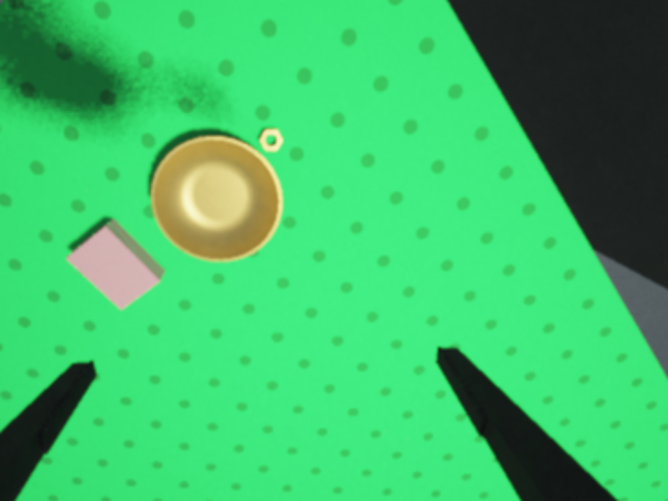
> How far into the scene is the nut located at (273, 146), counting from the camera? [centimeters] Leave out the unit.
39.2
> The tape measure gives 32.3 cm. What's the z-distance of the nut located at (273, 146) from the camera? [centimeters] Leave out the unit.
32.3
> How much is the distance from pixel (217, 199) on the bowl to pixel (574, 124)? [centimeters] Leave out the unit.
60.9
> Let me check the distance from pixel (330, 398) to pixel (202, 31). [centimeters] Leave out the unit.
37.3
